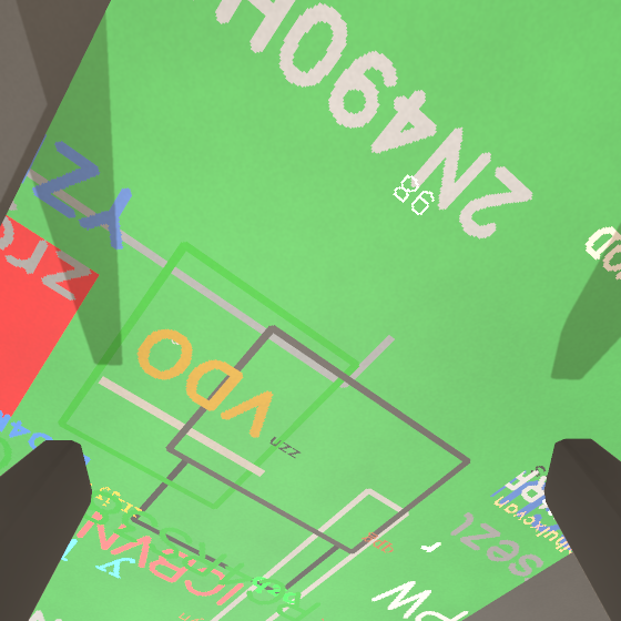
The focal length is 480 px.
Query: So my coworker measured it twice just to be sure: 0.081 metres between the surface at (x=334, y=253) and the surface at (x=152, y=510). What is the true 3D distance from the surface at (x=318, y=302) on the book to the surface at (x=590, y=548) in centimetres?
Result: roughly 6 centimeters
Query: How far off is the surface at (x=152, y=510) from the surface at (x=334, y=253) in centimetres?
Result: 8.1 centimeters
